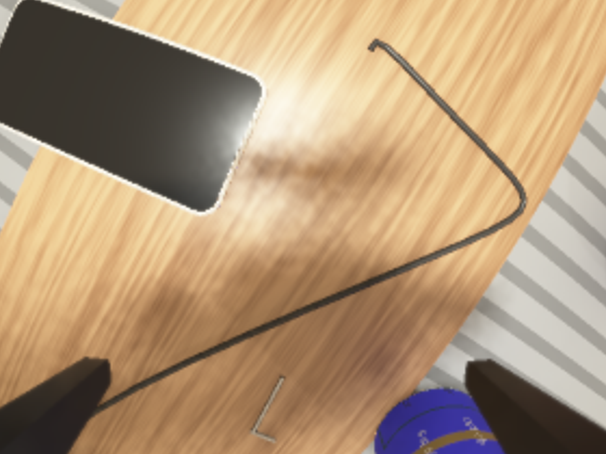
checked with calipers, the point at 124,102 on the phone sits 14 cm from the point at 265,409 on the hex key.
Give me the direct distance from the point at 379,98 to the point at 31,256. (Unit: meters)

0.162 m

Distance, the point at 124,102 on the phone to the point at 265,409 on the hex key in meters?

According to the information above, 0.14 m.

